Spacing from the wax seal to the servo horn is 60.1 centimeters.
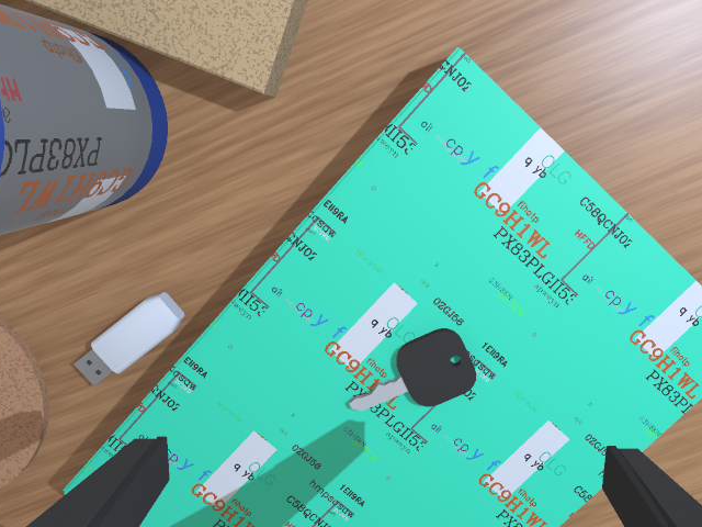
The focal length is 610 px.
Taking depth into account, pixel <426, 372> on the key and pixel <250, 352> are 6.4 centimeters apart.
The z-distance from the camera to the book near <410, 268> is 21.3 centimeters.
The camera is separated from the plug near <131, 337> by 24.5 centimeters.
